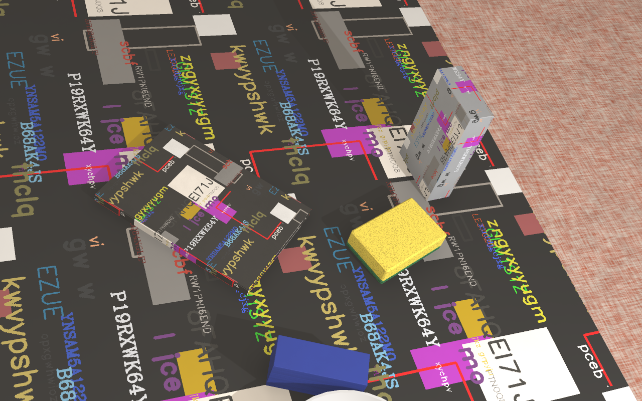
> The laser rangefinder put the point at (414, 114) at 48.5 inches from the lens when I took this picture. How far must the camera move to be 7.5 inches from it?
41 inches
